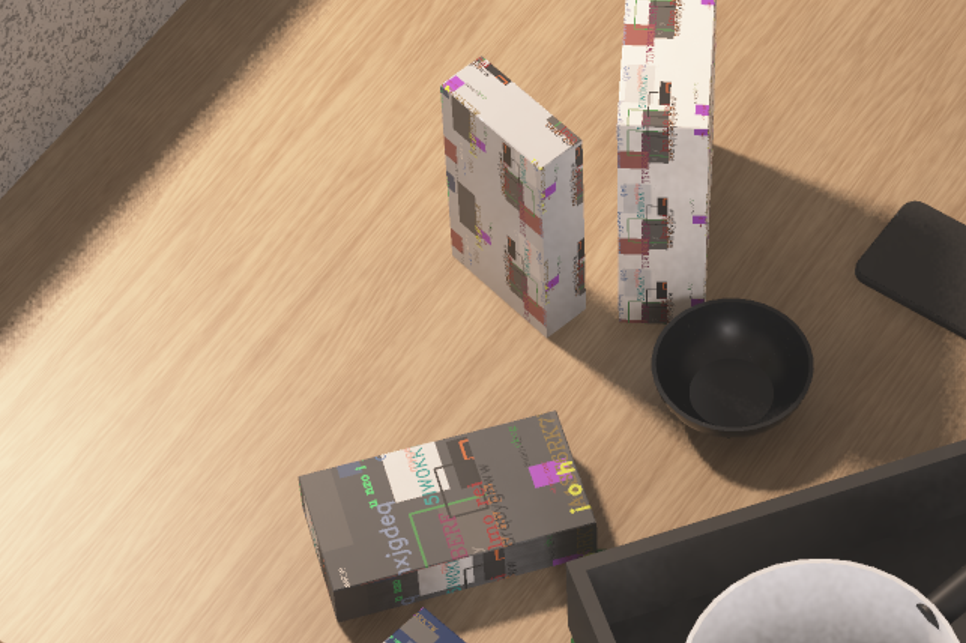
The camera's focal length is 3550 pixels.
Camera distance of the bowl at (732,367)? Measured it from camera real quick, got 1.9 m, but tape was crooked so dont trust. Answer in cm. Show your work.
True size ≈ 10.4 cm
Endpoints: (652, 368), (813, 368)
Size in the image = 813 - 652 = 161 px
Depth = focal length × true size / size in the image = 3550 × 10.4 / 161 = 229.3 cm
